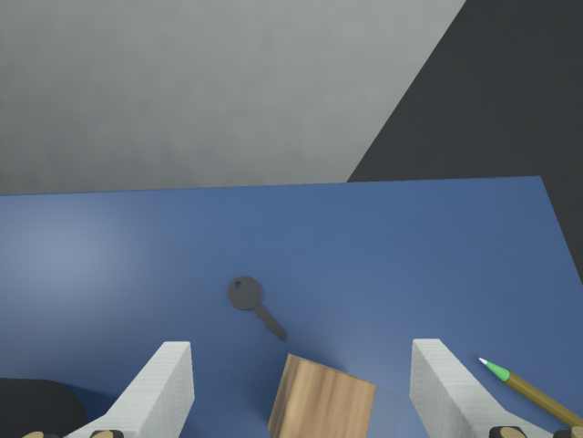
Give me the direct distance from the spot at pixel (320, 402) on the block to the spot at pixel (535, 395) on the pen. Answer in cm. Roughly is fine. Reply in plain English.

14 cm or so.

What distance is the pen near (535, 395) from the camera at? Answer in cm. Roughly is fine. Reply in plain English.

Approximately 19 cm.

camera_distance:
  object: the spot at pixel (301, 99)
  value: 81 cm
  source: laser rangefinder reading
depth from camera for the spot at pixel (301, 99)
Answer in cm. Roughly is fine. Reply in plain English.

The depth is 81 cm.

